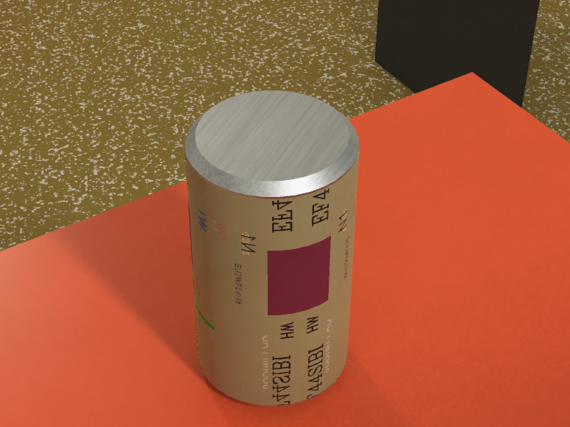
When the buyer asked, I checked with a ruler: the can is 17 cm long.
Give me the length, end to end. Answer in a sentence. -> The span of the can along its longest direction is 17 cm.
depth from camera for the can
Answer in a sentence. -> Along the camera's viewing axis, the can is 57.4 cm out.
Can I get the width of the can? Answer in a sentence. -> For the can, the width is 8.2 cm.
